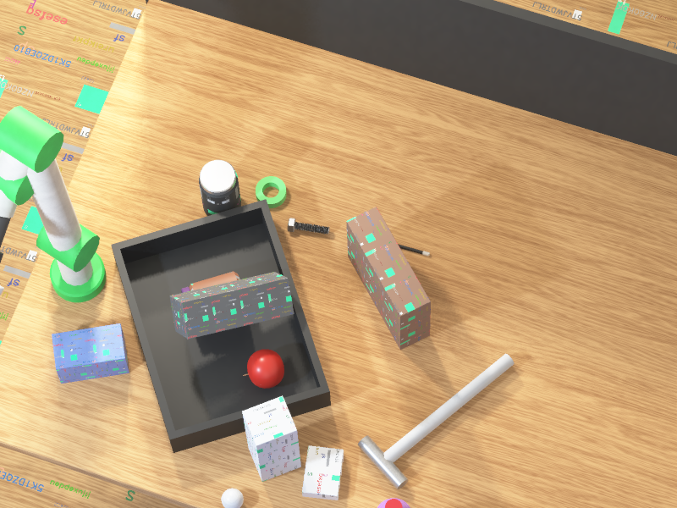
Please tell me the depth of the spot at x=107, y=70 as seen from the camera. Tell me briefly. Looks like 5.75 metres.
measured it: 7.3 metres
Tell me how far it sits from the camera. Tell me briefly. From what you told me, 7.3 metres.
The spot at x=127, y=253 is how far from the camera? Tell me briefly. 5.94 metres.
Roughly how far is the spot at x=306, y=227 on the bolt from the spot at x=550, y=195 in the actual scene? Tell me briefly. Straight line: 0.59 metres.
